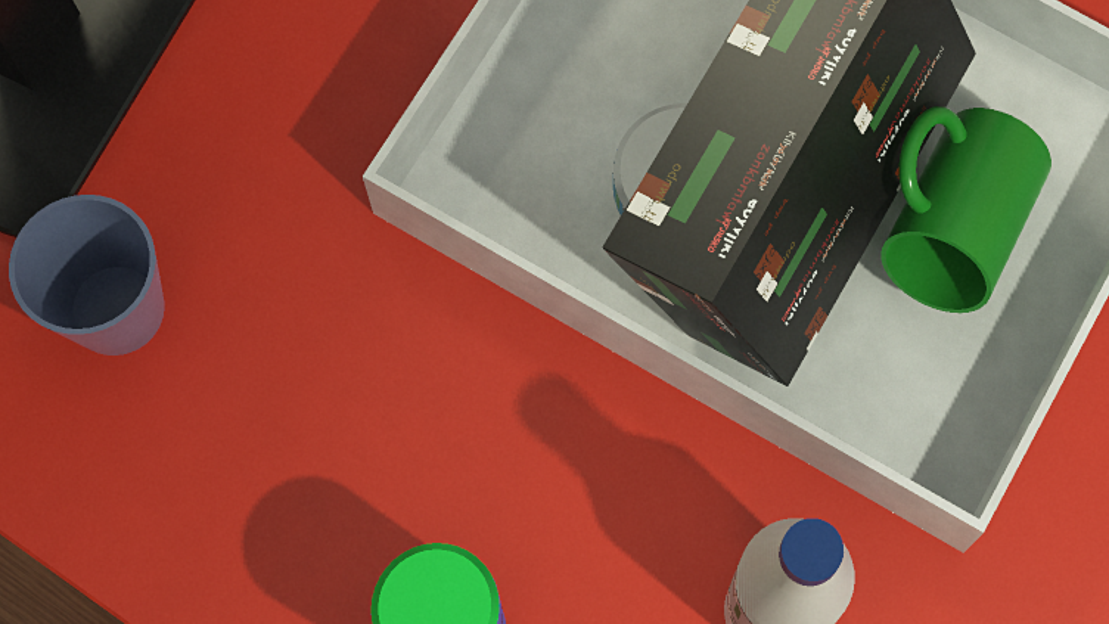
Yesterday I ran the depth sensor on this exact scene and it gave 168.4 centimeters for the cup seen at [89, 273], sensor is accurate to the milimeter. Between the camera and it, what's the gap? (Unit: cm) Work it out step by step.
Depth = 168.4 cm (as stated)
So the depth is 168.4 cm.
